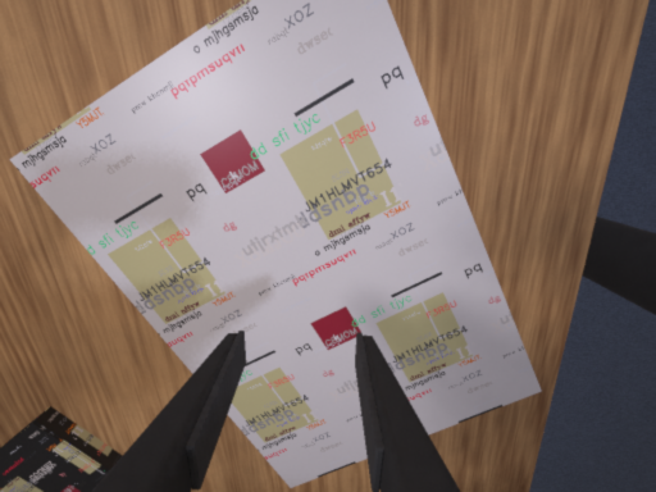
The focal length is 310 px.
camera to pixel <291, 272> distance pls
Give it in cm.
19
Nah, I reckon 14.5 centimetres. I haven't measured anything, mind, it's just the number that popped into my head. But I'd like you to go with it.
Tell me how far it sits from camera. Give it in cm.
19
